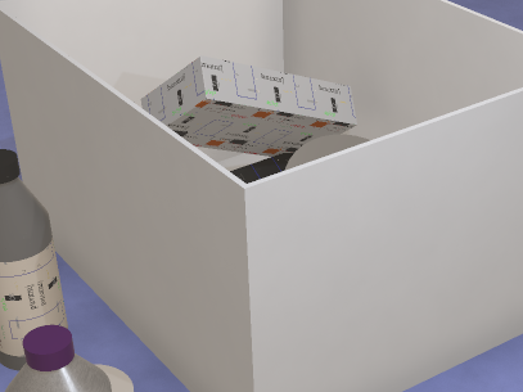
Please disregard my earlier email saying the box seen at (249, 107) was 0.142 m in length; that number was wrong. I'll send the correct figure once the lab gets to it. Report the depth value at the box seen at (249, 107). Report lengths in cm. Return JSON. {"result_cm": 89.3}
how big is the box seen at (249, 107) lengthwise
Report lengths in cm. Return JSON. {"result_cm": 18.3}
